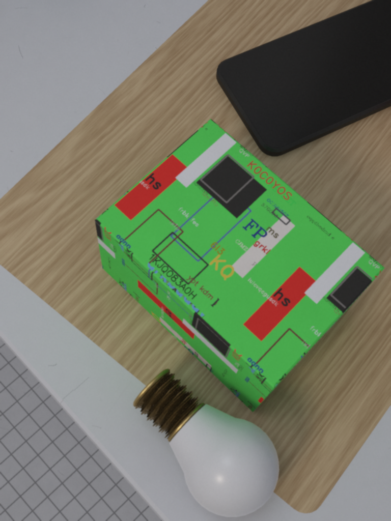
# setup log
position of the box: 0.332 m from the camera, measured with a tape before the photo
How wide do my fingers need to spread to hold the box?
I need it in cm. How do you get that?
Depth ≈ 33.2 cm (from the question)
Edge pixels: (143, 178), (319, 340)
Apparent size = √((319 - 143)² + (340 - 178)²) = 239 px
Focal length ≈ 710 px
Real size = depth × apparent size / focal length = 33.2 × 239 / 710 = 11.2 cm
